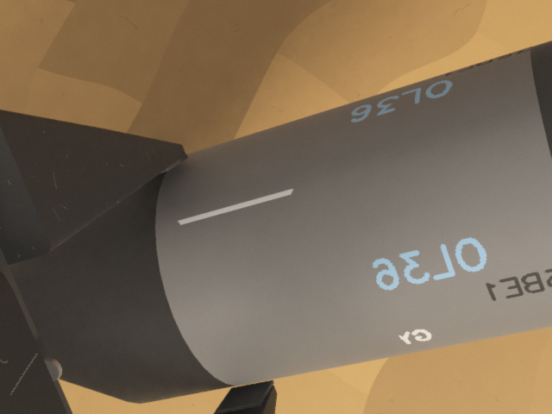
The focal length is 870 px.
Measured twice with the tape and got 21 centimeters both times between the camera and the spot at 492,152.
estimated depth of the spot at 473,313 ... 22.3 centimeters
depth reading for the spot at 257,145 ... 25 centimeters
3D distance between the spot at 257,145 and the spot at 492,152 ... 7 centimeters
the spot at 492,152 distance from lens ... 21 centimeters
